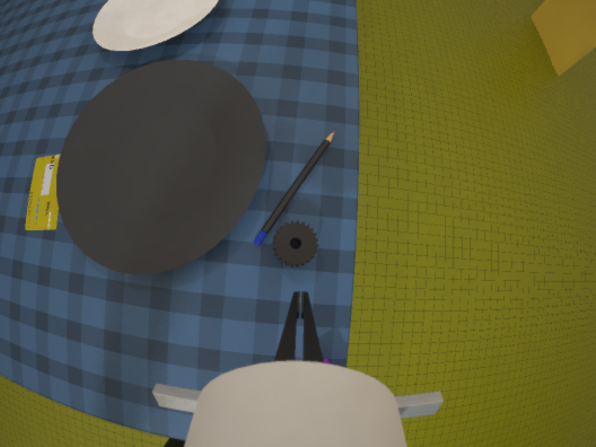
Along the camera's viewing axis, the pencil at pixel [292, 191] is 0.264 meters out.
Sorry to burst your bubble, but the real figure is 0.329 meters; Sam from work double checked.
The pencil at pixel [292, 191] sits 0.329 meters from the camera.
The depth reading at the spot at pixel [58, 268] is 0.298 meters.
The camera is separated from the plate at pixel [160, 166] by 0.327 meters.
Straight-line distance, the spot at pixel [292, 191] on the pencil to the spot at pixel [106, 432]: 1.503 meters.
